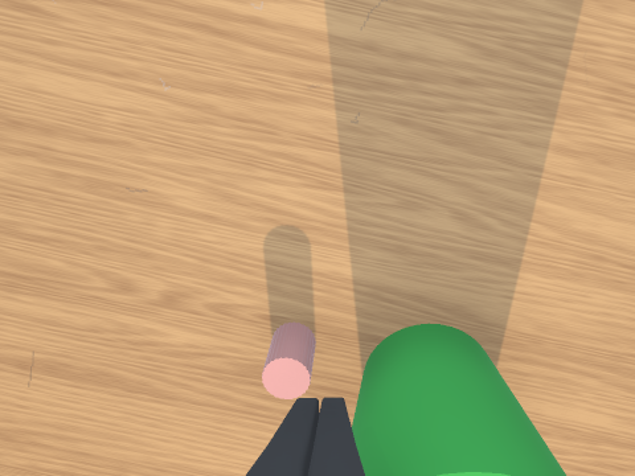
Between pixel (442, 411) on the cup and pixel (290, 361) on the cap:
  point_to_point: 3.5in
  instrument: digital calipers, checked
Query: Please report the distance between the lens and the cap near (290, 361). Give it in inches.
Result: 11.6in from the camera.
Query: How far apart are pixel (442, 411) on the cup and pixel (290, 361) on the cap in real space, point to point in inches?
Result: Straight line: 3.5in.
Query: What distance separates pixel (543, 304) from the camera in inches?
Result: The depth is 12.4in.
